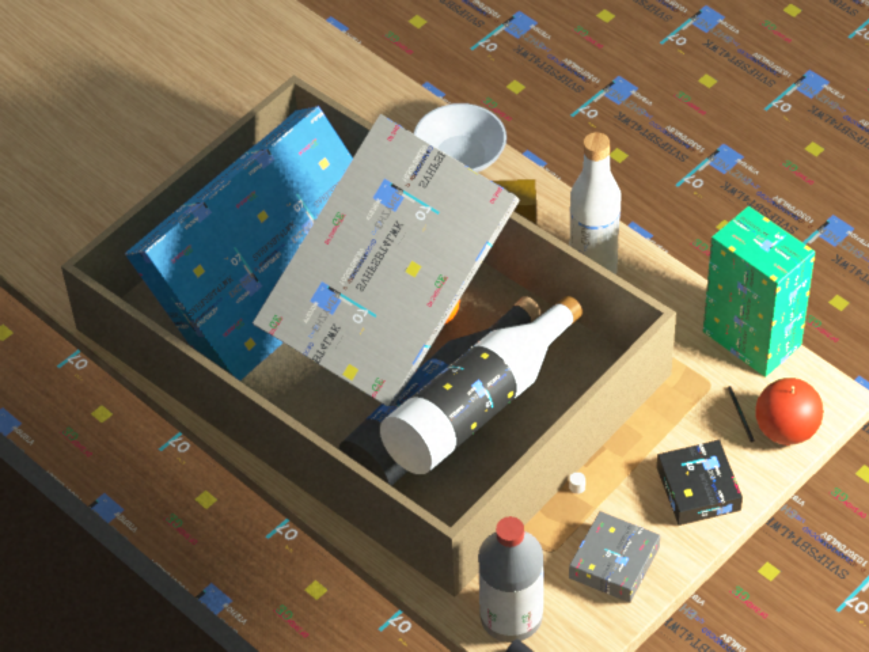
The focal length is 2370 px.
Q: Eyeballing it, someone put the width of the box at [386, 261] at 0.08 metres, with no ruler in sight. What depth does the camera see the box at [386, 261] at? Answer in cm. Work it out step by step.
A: Physical size ≈ 18.4 cm
Endpoints: (316, 218), (455, 303)
Size in the image = √((455 − 316)² + (303 − 218)²) = 163 px
Depth = focal length × physical size / size in the image = 2370 × 18.4 / 163 = 267.5 cm
